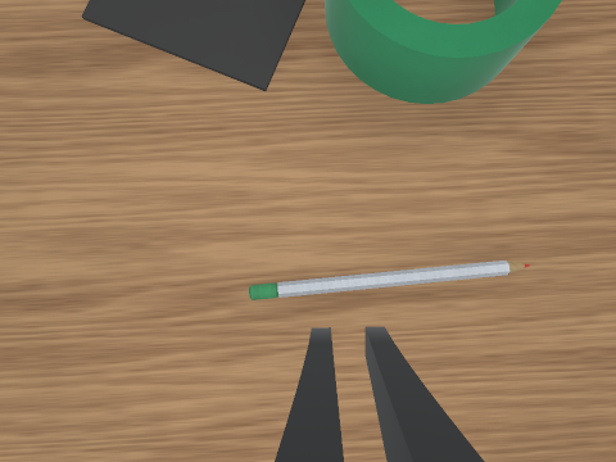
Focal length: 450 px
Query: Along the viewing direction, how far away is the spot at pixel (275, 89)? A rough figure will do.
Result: 23 cm.
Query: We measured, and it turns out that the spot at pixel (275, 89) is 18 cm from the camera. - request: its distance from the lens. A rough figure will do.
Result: 18 cm.
